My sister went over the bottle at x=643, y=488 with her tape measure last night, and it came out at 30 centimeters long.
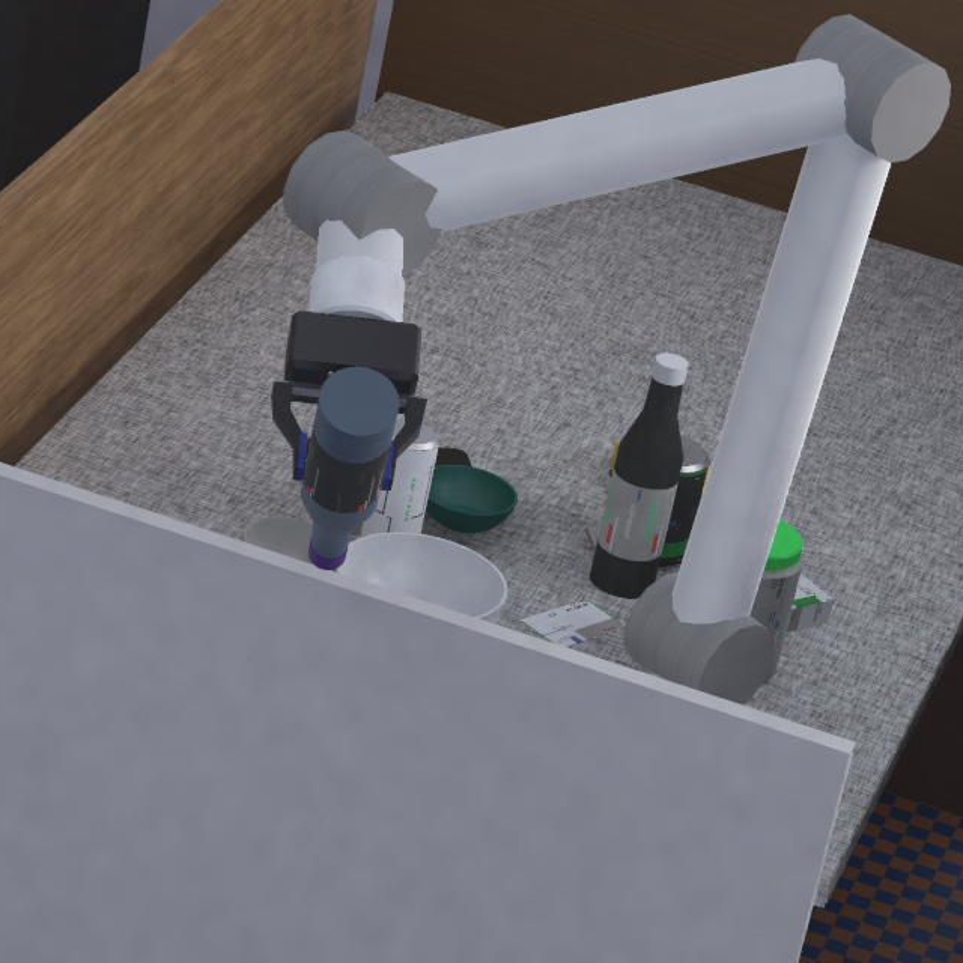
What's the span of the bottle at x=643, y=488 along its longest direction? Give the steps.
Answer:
True size = 30.0 cm (from the question)
So the length is 30.0 cm.
